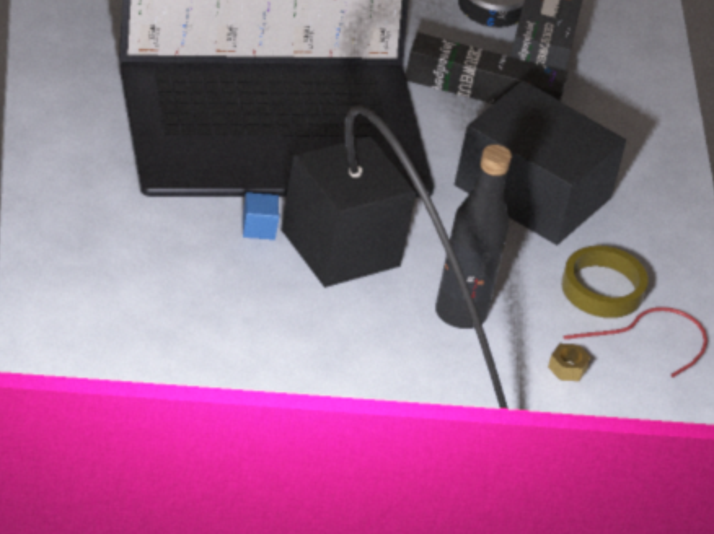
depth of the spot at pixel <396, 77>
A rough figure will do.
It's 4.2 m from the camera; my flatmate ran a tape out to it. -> 4.2 m
